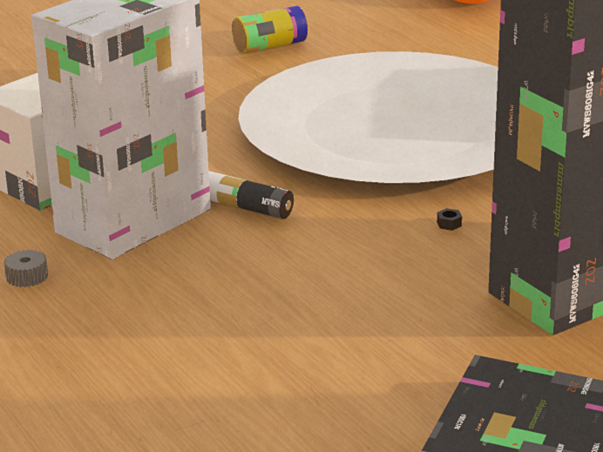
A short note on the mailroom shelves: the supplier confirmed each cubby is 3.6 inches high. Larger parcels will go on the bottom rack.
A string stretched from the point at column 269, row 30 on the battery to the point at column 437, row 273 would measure 16.2 inches.
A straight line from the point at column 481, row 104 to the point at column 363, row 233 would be 9 inches long.
